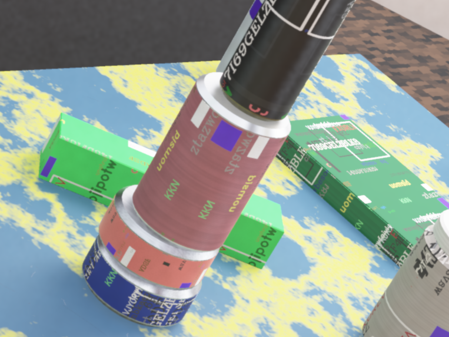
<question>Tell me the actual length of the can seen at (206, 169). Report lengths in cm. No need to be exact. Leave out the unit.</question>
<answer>11</answer>
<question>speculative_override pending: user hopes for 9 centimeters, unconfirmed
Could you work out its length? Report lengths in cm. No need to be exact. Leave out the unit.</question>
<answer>11</answer>
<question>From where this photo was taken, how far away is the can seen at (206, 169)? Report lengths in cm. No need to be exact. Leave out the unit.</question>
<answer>117</answer>
